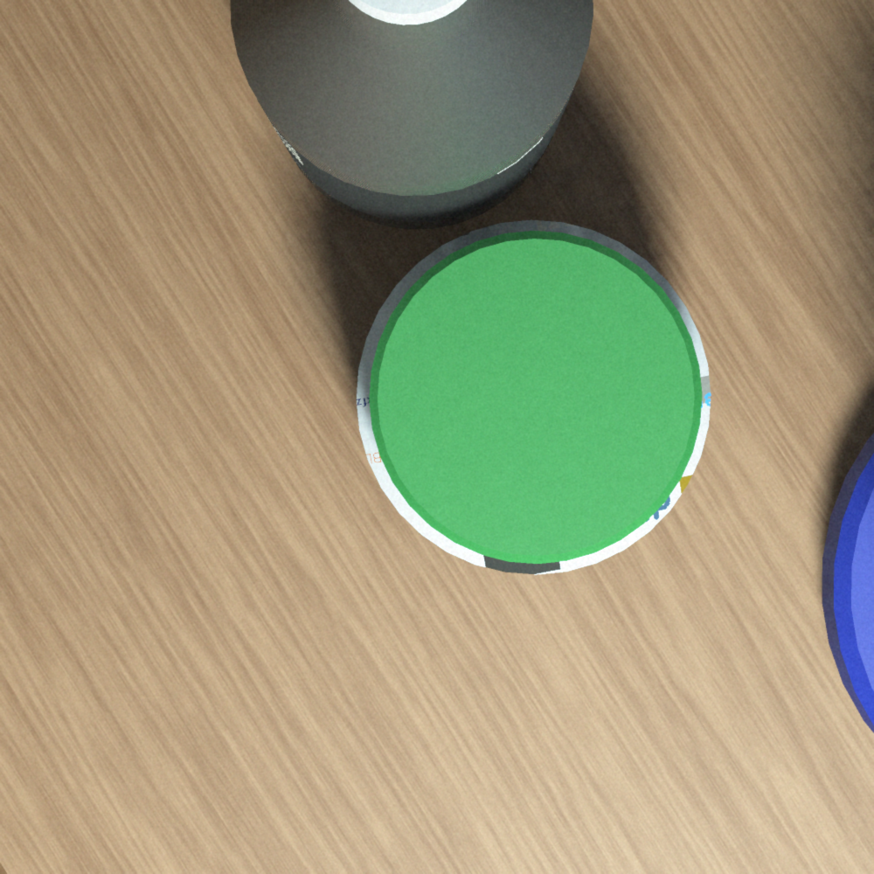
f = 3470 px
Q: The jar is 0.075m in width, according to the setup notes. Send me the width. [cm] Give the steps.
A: Physical size = 7.5 cm (as stated)
So the width is 7.5 cm.
